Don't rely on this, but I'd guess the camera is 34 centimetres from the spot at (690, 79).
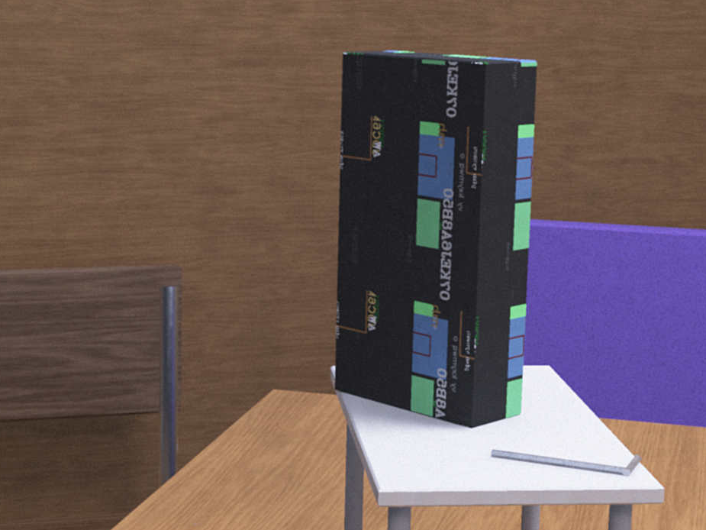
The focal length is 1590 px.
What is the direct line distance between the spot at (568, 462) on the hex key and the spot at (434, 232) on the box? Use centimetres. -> about 12.9 centimetres
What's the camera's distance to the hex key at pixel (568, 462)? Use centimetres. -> about 69.2 centimetres
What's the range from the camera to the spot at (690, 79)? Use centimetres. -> about 288.6 centimetres
